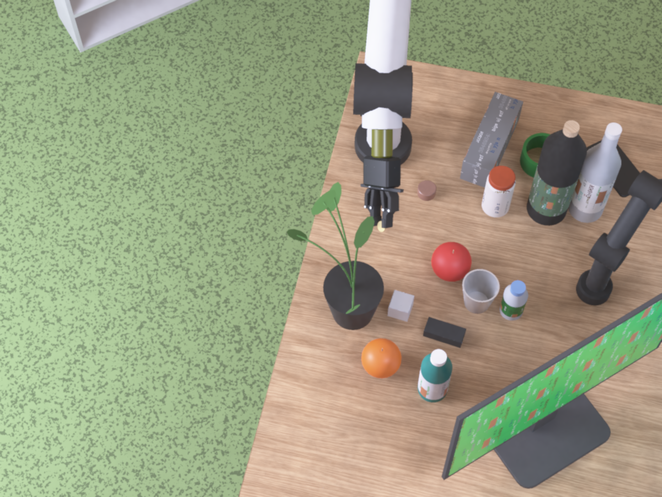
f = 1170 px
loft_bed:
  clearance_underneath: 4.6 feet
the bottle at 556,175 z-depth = 7.8 feet
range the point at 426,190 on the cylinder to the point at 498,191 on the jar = 0.6 feet
